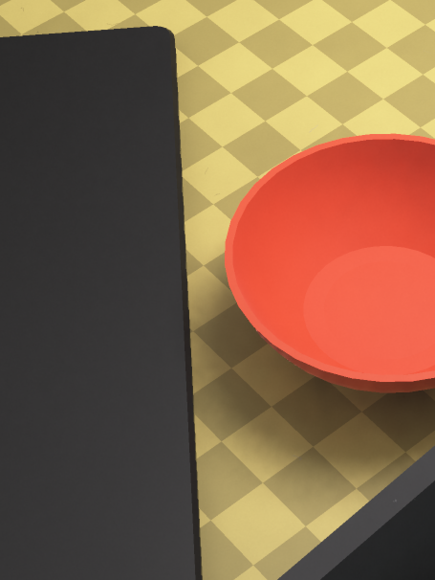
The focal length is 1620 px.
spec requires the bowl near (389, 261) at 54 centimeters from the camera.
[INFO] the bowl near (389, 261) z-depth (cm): 64
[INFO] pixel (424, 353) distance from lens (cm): 61
